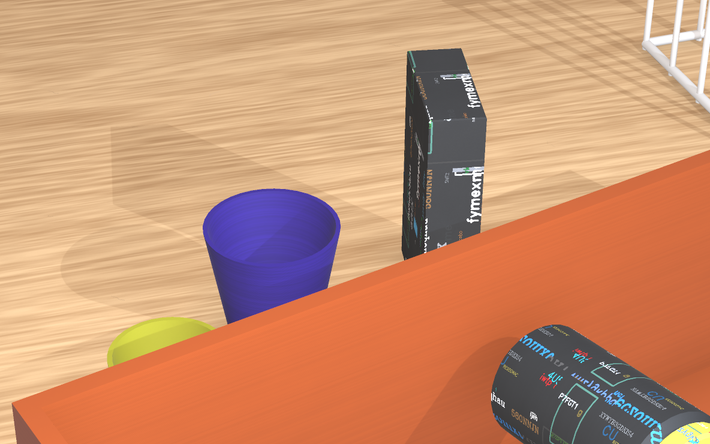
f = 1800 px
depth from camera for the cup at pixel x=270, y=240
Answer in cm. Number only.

123.2

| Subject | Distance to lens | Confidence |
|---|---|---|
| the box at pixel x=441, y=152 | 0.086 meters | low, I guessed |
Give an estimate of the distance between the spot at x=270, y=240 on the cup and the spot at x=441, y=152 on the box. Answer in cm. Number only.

15.7

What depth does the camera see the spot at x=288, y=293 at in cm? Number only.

116.5

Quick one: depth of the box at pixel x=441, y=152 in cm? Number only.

114

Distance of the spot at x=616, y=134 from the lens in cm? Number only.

142.8

